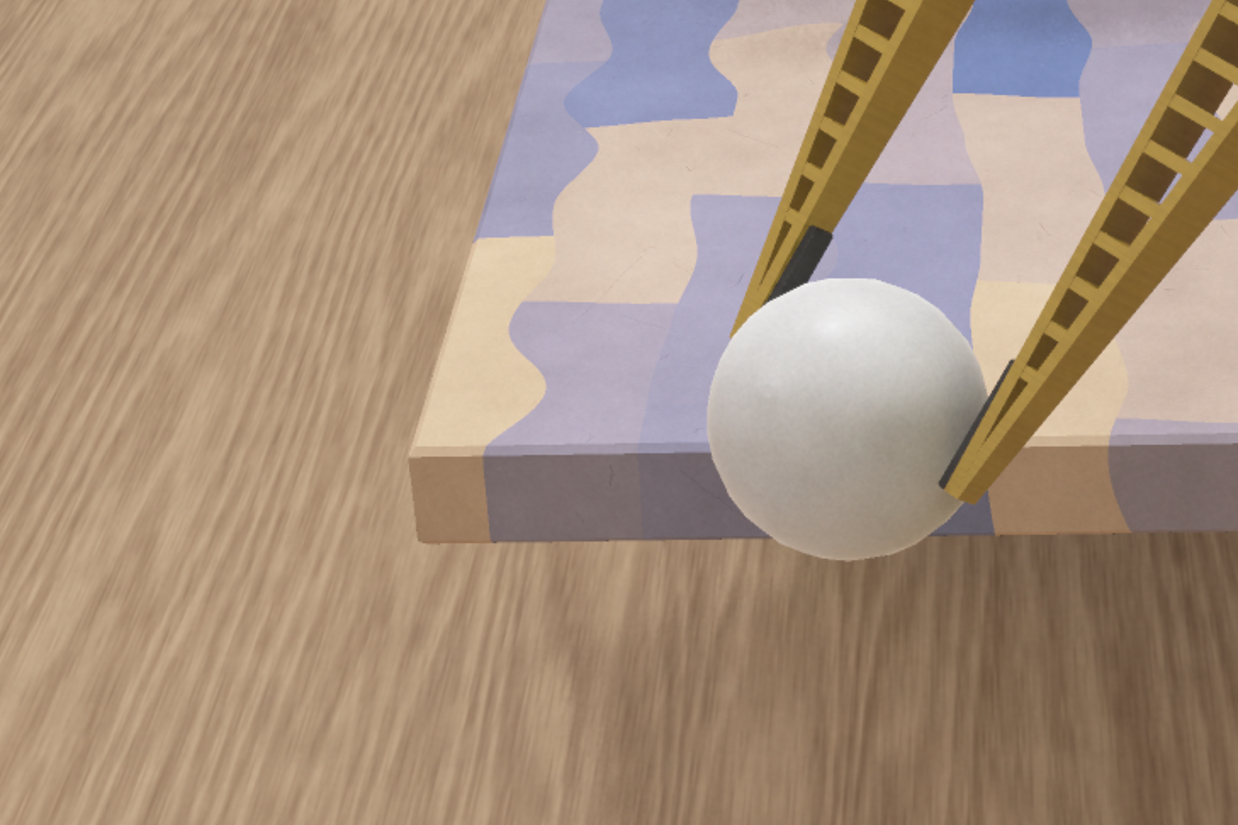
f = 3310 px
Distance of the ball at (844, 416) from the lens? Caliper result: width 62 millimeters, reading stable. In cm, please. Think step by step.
Actual size = 6.2 cm (your figure)
Edge pixels: (712, 387), (961, 444)
Size in the image = √((961 − 712)² + (444 − 387)²) = 255 px
Distance from the camera = focal length × actual size ÷ size in the image = 3310 × 6.2 ÷ 255 = 80.5 cm
